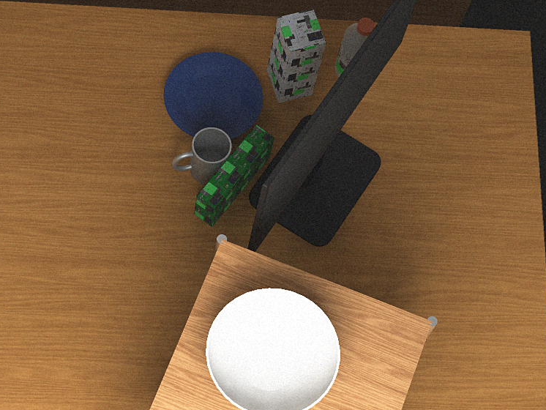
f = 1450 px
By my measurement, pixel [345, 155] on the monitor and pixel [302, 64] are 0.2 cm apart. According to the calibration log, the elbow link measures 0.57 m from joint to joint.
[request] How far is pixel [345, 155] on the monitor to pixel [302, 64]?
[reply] It looks closer to 0.2 m, so I'd double-check that 0.2 cm.
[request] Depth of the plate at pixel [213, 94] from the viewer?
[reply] 2.67 m, roughly.
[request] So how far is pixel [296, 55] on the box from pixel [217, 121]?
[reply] 0.22 m
